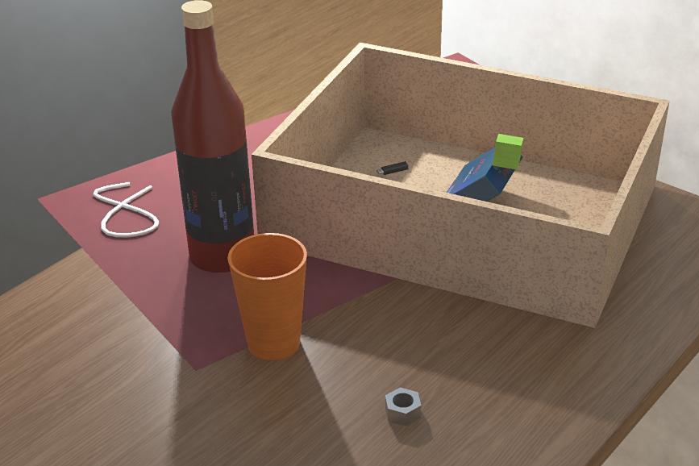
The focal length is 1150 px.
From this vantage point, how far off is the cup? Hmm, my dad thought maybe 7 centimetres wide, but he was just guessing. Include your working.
Physical size ≈ 6.5 cm
Edges: (236, 296), (303, 296)
Size in the image = 303 - 236 = 67 px
Depth = focal length × physical size / size in the image = 1150 × 6.5 / 67 = 111.6 cm
